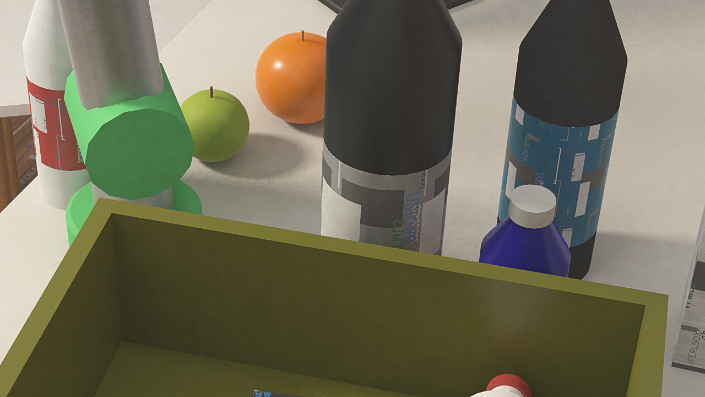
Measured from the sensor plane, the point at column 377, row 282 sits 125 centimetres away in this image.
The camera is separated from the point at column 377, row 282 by 125 centimetres.
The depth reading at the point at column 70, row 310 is 120 centimetres.
